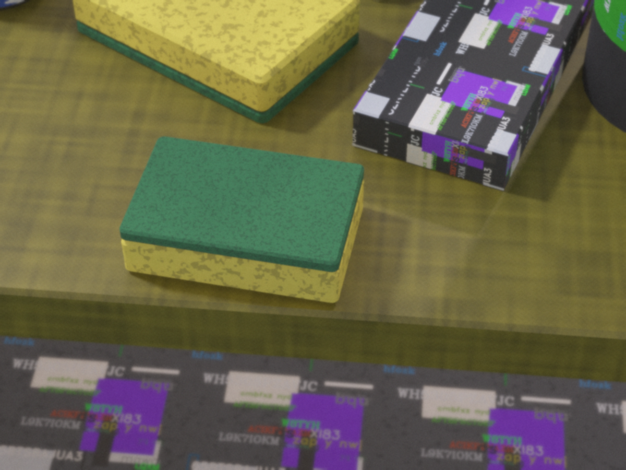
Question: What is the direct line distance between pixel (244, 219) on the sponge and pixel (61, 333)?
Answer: 9 centimeters

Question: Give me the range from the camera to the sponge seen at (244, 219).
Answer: 52.5 centimeters

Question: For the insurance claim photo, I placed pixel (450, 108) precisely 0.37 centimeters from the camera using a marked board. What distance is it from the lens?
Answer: About 57.3 centimeters, going by the photo. Is 0.37 centimeters a typo?

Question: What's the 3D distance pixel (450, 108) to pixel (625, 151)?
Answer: 7.9 centimeters

